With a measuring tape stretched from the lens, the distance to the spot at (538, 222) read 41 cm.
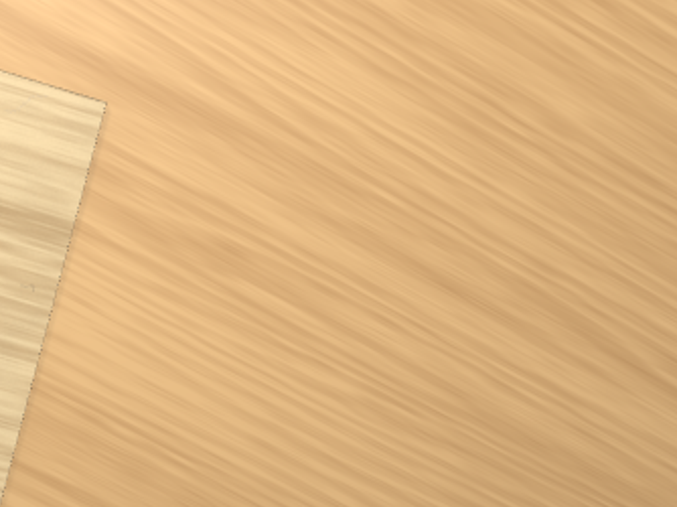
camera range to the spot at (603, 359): 43 cm
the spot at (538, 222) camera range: 41 cm
